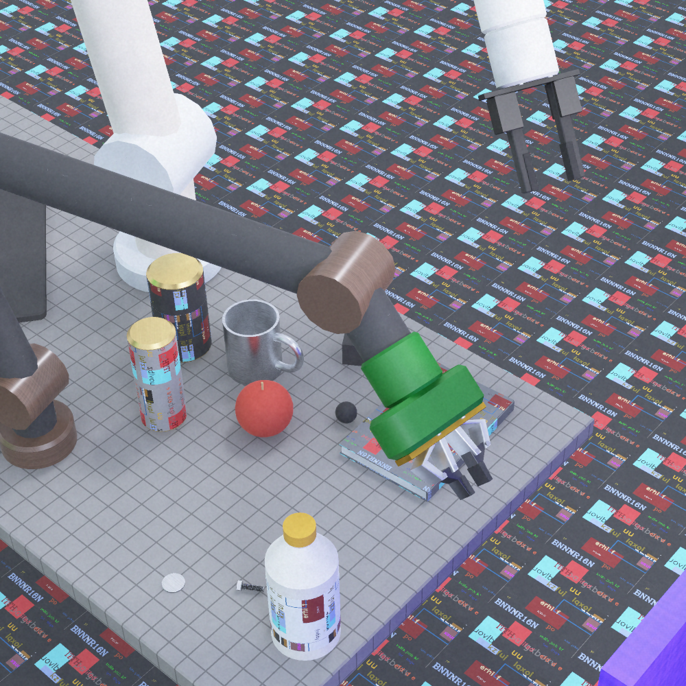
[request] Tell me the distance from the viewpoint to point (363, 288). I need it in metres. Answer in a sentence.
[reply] It's 1.145 m away.
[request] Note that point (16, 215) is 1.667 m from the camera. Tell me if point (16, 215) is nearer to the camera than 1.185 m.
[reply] No
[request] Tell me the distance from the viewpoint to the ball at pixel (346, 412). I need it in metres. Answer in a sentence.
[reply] The depth is 1.38 m.
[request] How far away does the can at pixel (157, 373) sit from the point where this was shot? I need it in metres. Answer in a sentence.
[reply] The depth is 1.331 m.
